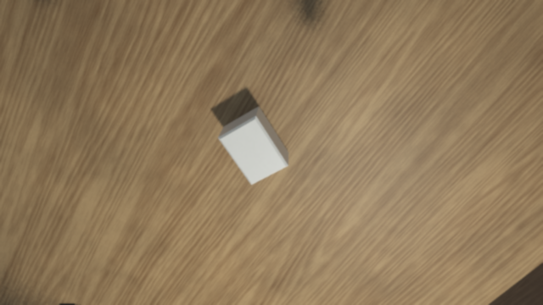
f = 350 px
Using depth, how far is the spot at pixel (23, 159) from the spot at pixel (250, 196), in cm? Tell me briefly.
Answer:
Estimated: 14.6 cm.
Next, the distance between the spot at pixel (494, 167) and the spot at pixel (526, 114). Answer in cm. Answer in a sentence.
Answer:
That's roughly 3.4 cm.
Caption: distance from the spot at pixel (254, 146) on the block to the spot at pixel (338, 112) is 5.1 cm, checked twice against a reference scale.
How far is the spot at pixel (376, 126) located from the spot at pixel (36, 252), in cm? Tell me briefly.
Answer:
25 cm
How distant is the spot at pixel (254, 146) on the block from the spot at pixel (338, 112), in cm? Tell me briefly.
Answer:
From what you told me, 5.1 cm.
